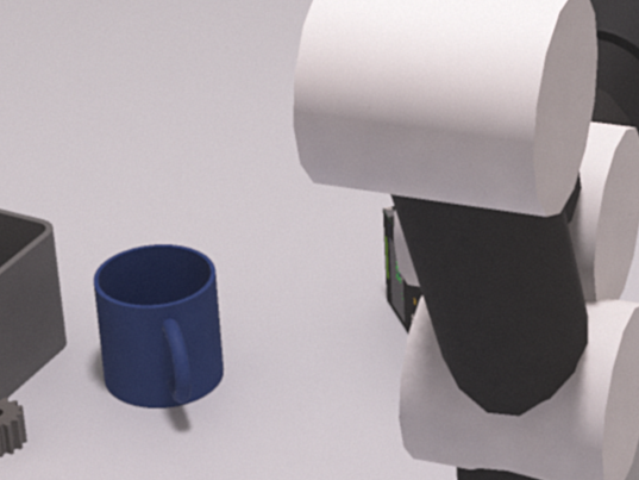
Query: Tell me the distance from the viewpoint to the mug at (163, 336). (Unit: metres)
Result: Approx. 1.533 metres.
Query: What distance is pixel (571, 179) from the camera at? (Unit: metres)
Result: Approx. 1.025 metres.
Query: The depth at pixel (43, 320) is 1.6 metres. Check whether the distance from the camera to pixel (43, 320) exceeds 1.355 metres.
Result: Yes.
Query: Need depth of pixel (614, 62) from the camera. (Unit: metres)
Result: Approx. 1.277 metres.
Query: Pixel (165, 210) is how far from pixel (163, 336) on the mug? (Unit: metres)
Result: Approx. 0.262 metres.
